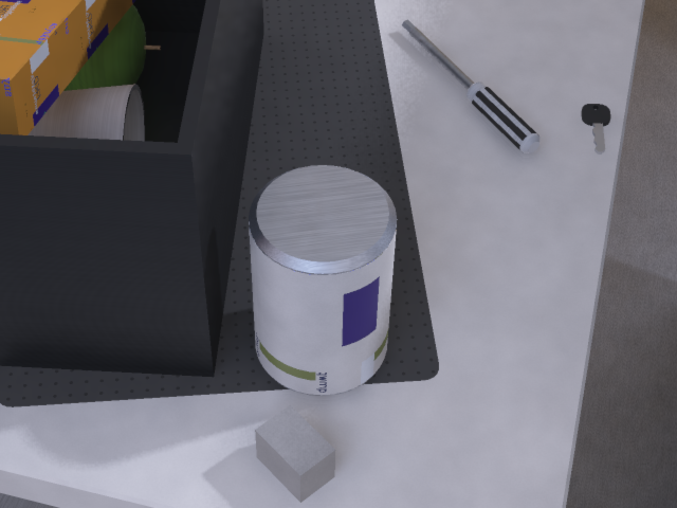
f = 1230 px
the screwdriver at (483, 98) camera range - 32 in
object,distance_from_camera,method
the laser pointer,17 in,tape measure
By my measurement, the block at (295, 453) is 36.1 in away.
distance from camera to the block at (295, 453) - 36.1 in
